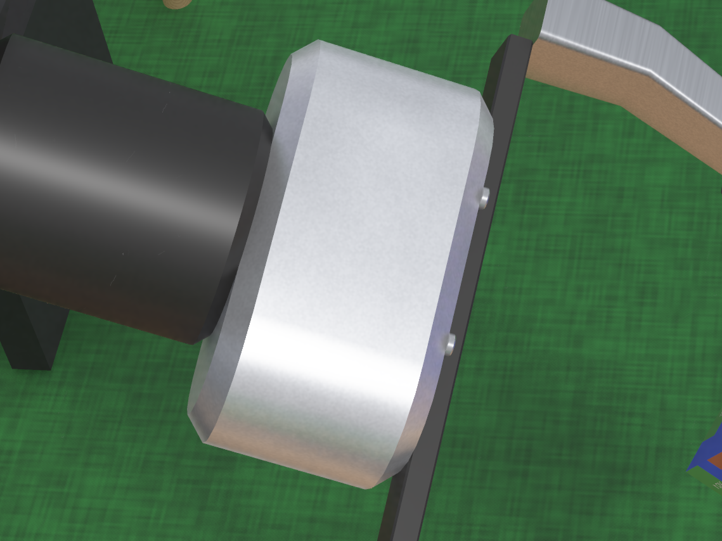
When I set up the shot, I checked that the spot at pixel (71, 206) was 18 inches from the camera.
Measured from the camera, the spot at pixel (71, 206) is 18 inches away.
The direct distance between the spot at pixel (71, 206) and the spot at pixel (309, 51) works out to 2.6 inches.
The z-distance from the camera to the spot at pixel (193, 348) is 71 inches.
